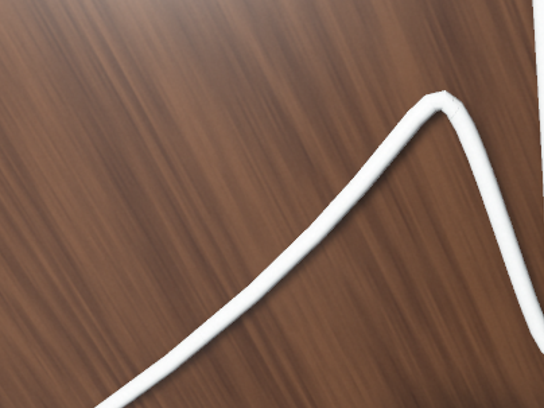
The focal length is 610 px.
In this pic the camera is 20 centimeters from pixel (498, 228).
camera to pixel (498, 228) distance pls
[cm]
20 centimeters
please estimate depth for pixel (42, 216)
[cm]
around 24 centimeters
